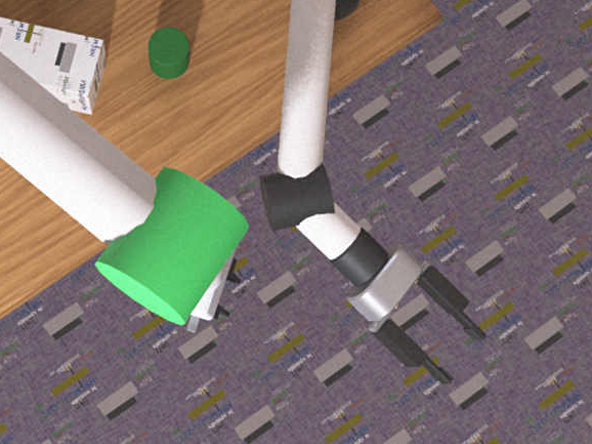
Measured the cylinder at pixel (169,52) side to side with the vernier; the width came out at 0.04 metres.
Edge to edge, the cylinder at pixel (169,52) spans 0.04 metres.
